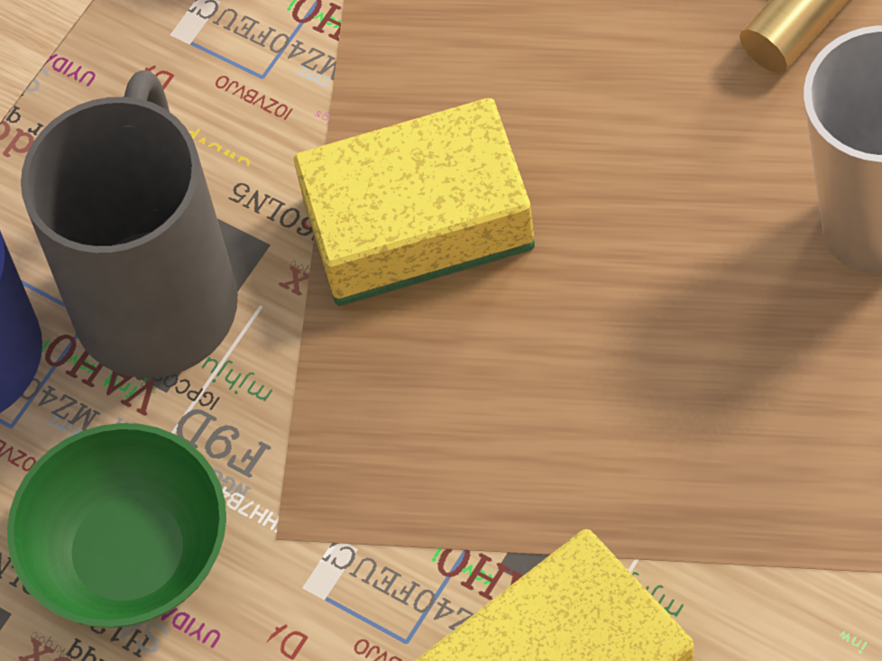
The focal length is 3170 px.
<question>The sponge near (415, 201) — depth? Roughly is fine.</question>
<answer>roughly 1.4m</answer>
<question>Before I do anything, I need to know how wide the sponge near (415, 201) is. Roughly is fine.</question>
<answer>roughly 0.1m</answer>
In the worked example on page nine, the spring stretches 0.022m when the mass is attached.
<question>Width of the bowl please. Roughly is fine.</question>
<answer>roughly 0.1m</answer>
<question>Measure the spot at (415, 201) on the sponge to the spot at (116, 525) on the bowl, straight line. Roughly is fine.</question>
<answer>roughly 0.2m</answer>
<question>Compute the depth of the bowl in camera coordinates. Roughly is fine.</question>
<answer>roughly 1.4m</answer>
